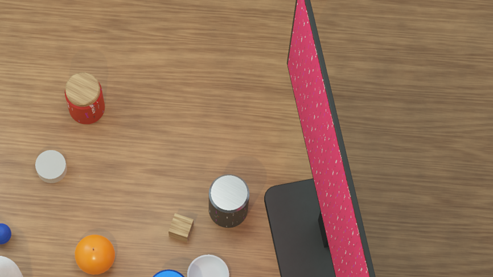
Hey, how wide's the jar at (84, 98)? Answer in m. 0.07 meters.
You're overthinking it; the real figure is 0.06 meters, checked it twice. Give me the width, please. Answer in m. 0.06 meters.
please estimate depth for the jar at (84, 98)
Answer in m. 2.36 meters.
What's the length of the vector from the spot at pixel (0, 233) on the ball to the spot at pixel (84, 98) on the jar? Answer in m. 0.26 meters.
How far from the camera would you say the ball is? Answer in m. 2.37 meters.
